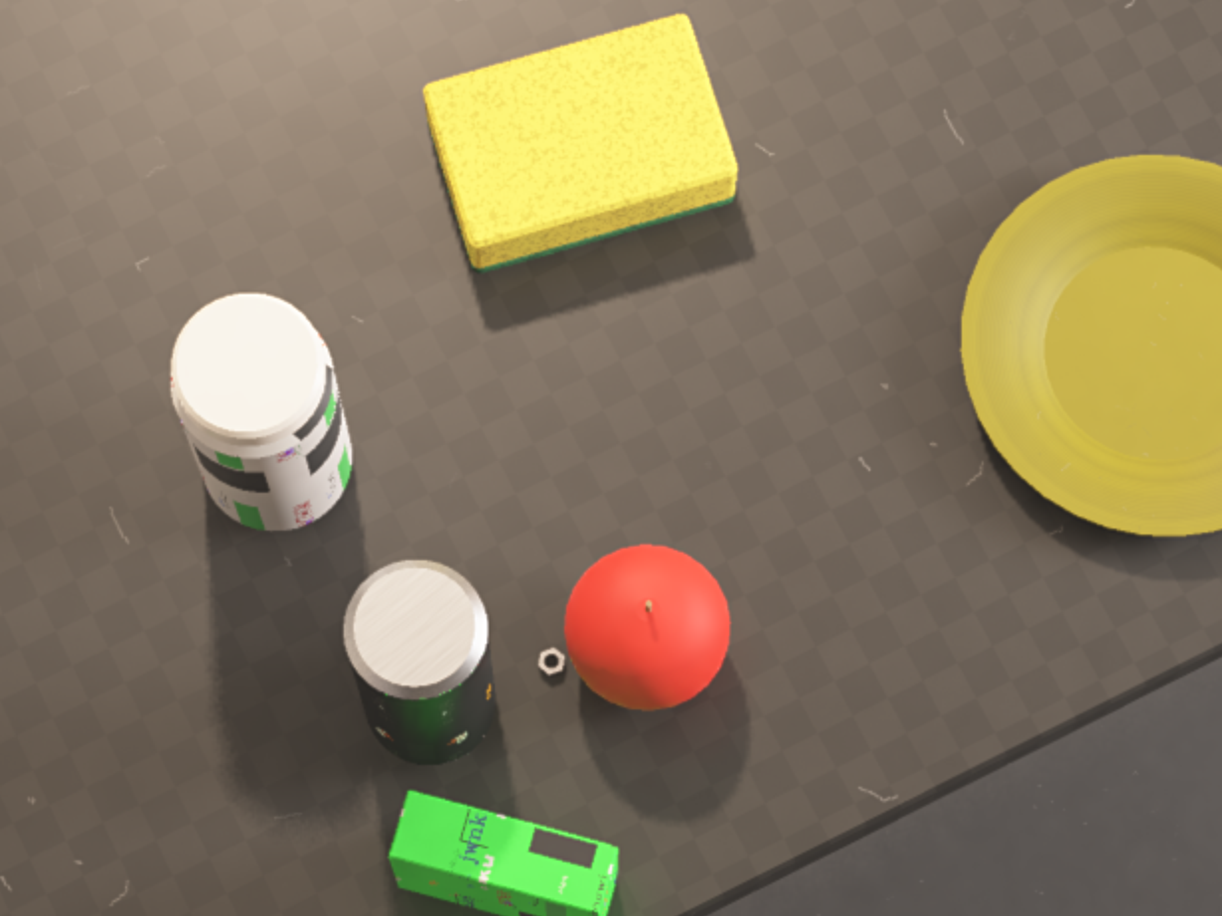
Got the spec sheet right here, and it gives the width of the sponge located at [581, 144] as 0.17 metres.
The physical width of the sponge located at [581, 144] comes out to 0.17 metres.
